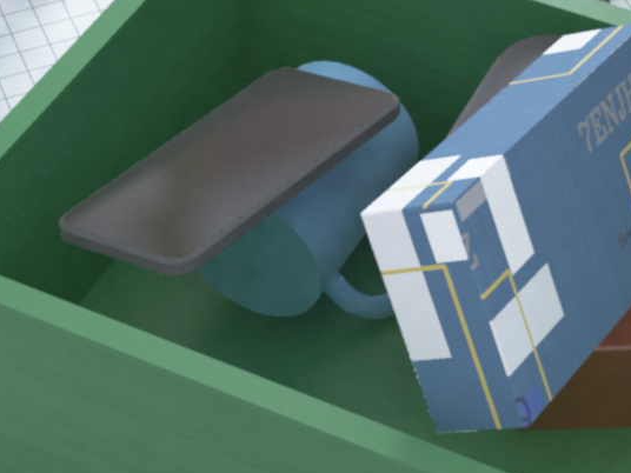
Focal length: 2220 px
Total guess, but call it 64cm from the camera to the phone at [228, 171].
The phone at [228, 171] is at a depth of 88.6cm.
